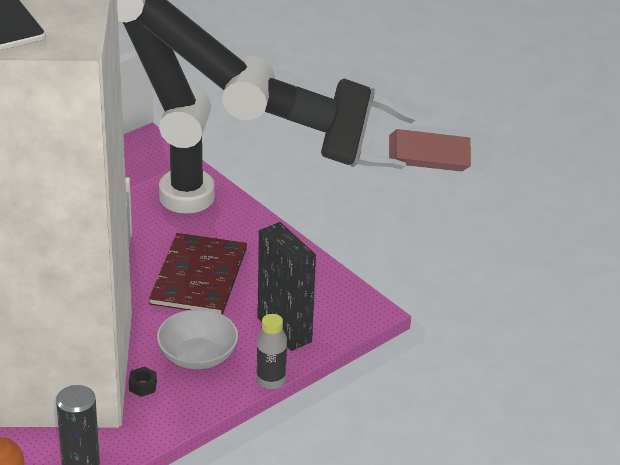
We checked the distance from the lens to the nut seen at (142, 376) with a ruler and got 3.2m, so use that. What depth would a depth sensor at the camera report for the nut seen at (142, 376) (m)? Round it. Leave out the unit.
3.2
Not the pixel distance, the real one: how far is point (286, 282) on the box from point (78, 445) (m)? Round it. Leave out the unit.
0.5
